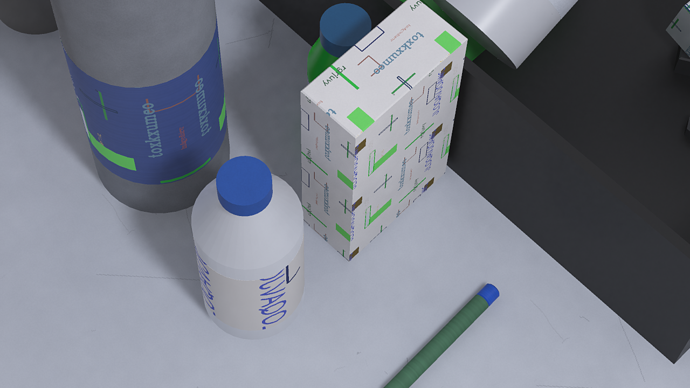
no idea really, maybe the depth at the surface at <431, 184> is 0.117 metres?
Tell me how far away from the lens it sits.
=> 0.963 metres.
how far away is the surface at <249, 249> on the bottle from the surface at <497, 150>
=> 0.179 metres.
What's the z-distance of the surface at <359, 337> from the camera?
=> 0.918 metres.
